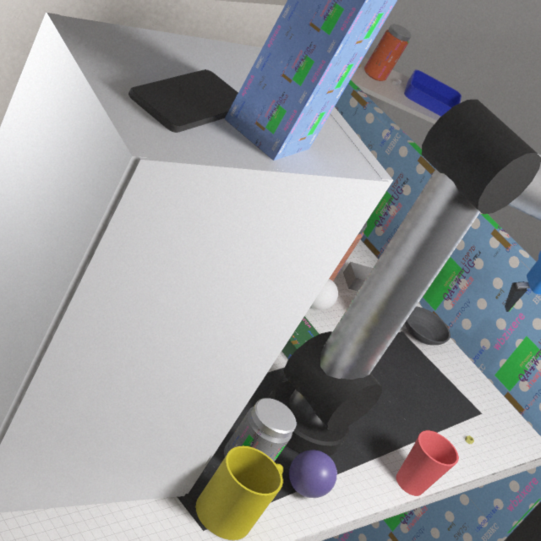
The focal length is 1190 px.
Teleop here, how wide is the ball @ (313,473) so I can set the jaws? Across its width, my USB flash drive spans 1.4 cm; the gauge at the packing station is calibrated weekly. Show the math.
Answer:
Distance ≈ 165.6 cm
Edge pixels: (289, 474), (336, 474)
Apparent size = 336 - 289 = 47 px
Physical size = distance × apparent size / focal length = 165.6 × 47 / 1190 = 6.5 cm
